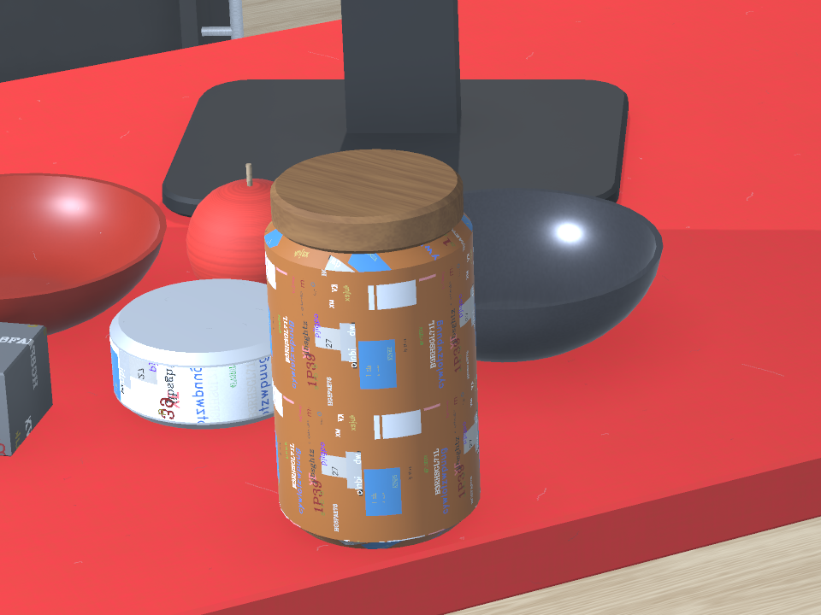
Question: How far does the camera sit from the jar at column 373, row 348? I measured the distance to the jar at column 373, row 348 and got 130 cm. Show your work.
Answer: Depth = 130.0 cm (your figure)
There's nothing to calculate: the depth is 130.0 cm.
